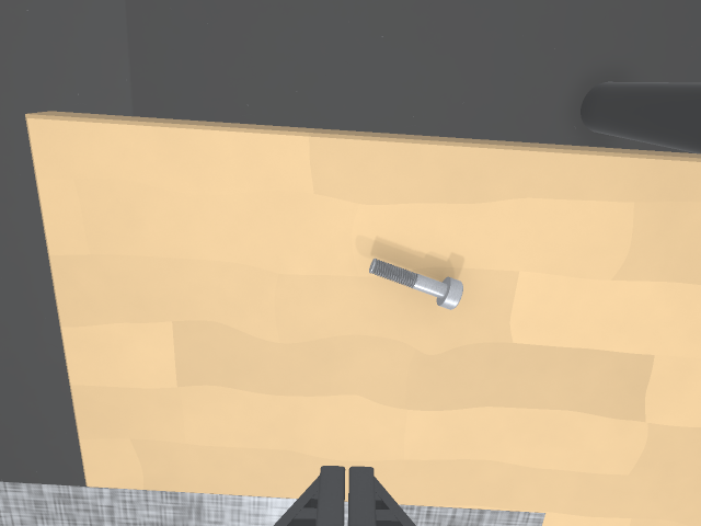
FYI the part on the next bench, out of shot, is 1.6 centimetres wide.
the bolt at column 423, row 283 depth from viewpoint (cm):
29
